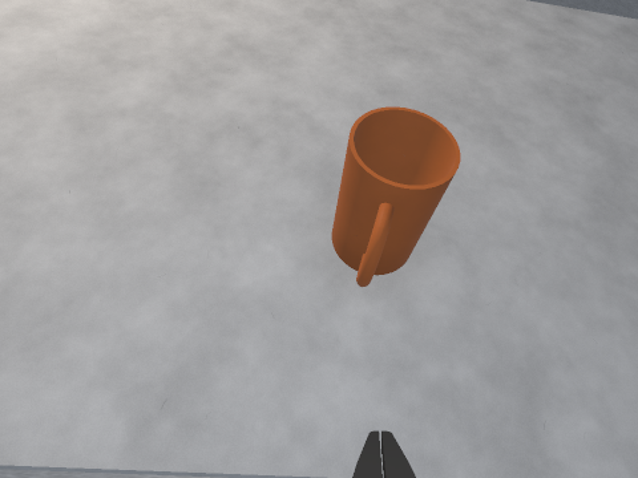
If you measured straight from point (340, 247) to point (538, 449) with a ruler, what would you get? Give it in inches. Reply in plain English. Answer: The straight-line distance between point (340, 247) and point (538, 449) is 8 inches.
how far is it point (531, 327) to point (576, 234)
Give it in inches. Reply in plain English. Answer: The 3D distance between point (531, 327) and point (576, 234) comes to 4.9 inches.
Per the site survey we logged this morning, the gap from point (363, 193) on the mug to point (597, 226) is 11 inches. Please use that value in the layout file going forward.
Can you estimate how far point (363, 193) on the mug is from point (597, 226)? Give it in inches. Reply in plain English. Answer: The vector from point (363, 193) on the mug to point (597, 226) has a length of 11 inches.
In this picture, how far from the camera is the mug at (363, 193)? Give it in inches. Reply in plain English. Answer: The camera depth at the mug at (363, 193) is 9.4 inches.
